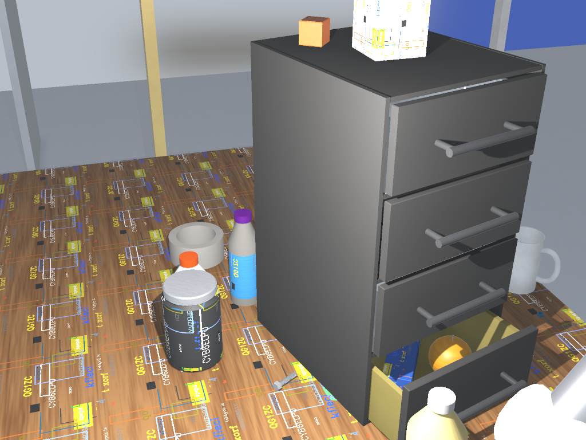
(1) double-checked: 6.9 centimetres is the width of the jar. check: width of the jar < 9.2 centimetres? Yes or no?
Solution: yes
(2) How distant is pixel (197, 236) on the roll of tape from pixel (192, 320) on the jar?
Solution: 32.4 centimetres
